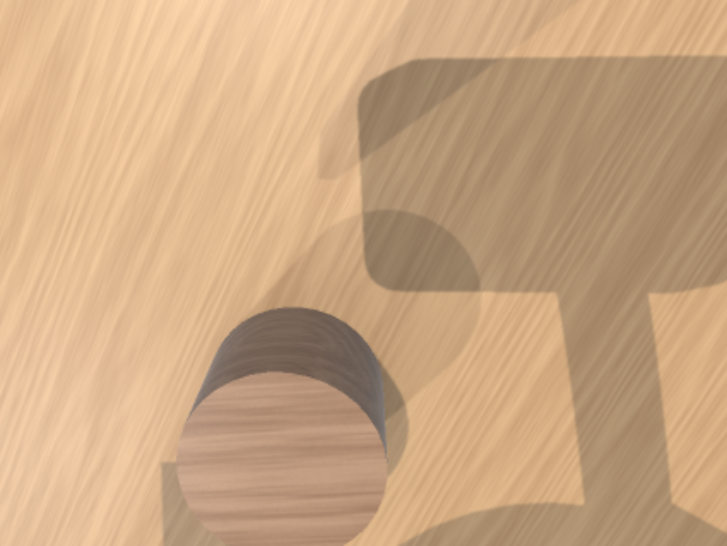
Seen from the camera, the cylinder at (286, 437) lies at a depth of 153 mm.
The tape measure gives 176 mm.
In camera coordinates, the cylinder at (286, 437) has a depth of 176 mm.
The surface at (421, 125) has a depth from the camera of 196 mm.
